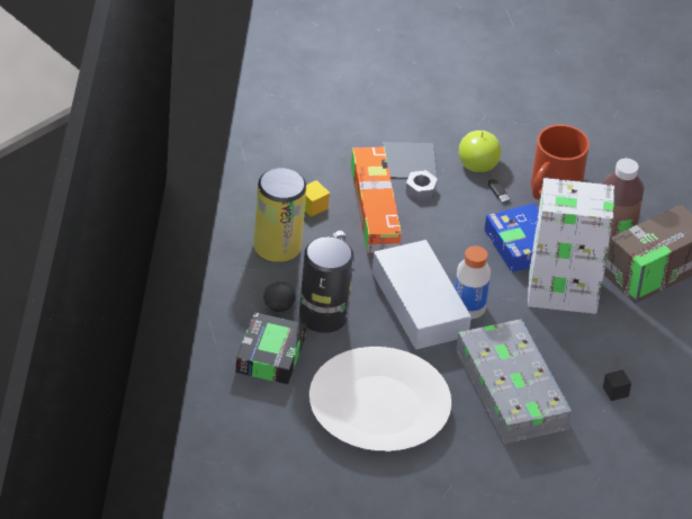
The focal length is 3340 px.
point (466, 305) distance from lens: 450 centimeters
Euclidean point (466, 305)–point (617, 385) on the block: 24 centimeters
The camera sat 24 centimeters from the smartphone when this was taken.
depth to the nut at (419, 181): 469 centimeters
